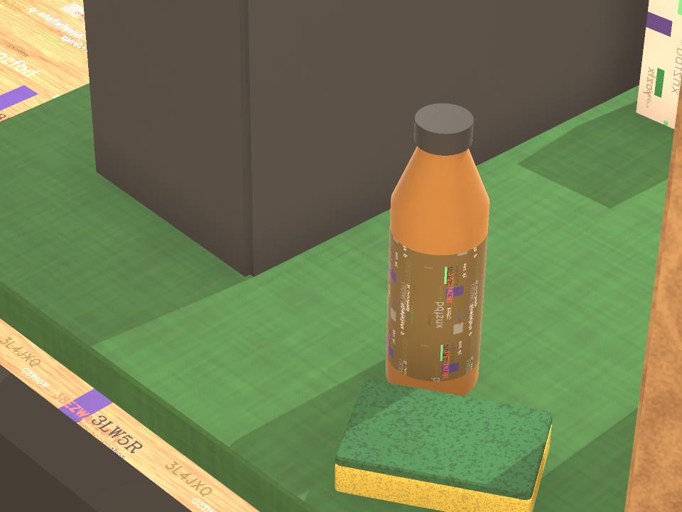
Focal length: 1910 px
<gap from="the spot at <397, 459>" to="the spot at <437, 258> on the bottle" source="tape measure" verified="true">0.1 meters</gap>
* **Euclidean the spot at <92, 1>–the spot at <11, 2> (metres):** 1.771
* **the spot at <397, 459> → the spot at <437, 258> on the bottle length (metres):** 0.1
